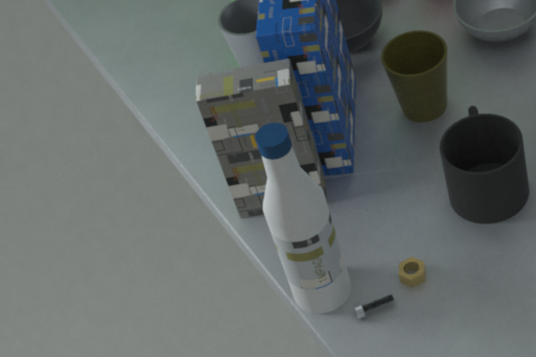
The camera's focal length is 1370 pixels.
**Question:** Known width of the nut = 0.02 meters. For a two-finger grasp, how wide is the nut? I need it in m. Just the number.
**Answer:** 0.02

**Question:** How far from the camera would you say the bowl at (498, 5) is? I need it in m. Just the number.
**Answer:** 1.23

